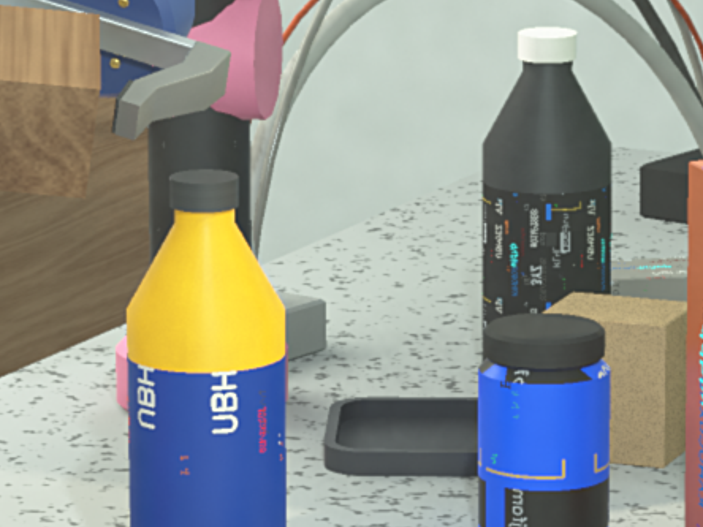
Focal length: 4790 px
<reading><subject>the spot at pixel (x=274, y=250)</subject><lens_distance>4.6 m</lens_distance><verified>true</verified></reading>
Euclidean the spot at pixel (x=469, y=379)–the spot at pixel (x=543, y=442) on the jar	0.3 m
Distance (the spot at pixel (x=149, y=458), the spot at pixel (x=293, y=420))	0.3 m
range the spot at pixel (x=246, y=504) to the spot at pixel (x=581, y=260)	0.3 m
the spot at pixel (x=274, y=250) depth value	4.6 m
